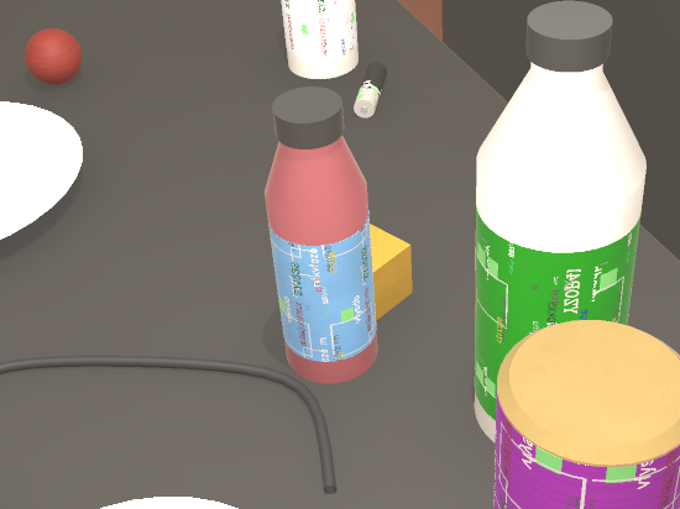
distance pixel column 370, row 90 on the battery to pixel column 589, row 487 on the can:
42.4 cm
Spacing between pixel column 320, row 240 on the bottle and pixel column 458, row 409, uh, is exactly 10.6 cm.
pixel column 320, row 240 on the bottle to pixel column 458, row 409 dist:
10.6 cm
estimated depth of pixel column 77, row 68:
76.4 cm
